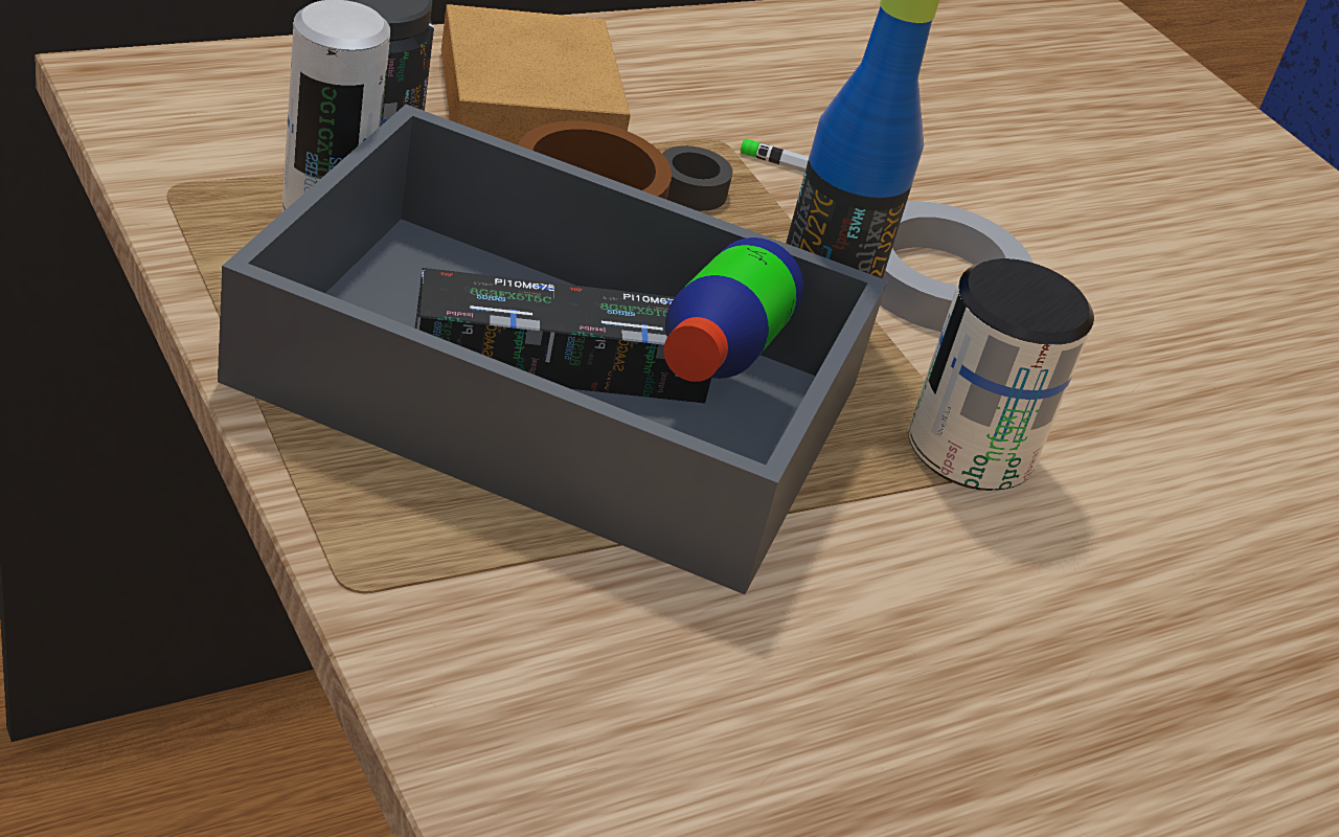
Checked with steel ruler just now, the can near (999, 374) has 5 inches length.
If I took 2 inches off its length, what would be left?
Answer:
It works out to 3 inches.
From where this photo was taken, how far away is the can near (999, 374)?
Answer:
38.2 inches.
